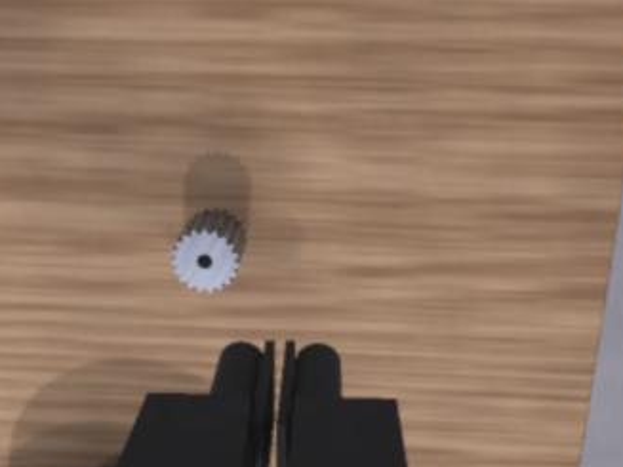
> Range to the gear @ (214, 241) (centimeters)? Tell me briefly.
Roughly 25 centimetres.
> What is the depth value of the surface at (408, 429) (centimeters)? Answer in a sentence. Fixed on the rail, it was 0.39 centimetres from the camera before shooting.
About 31 centimetres, going by the photo. Is 0.39 centimetres a typo?
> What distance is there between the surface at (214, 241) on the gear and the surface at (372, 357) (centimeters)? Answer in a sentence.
I'd say 9.3 centimetres.
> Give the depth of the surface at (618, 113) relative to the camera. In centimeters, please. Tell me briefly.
Around 24.8 centimetres.
